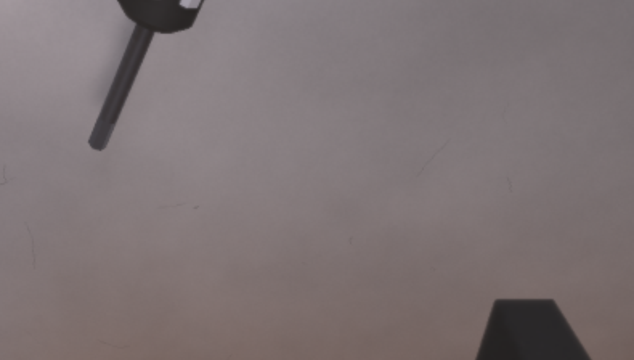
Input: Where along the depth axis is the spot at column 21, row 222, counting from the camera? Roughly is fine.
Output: approximately 25 centimeters
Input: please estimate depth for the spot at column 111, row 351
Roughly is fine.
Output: approximately 29 centimeters
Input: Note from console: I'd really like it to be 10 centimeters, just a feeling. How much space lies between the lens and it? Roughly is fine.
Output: approximately 29 centimeters
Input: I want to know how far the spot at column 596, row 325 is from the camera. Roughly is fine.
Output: approximately 31 centimeters
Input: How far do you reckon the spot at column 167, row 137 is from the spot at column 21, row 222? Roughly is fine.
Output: approximately 6 centimeters
